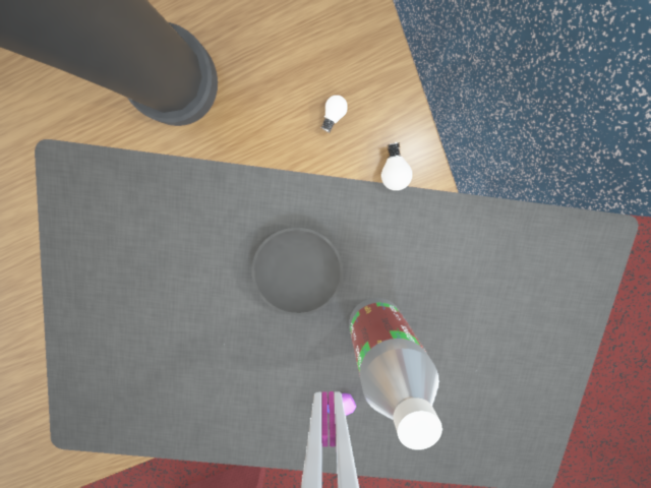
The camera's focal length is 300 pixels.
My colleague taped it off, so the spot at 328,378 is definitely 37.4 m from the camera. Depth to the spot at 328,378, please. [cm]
37.4 m can't be right. It looks like about 37.4 centimeters.
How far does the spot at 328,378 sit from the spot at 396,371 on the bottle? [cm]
16.7 centimeters
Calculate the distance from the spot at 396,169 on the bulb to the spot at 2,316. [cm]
48.1 centimeters
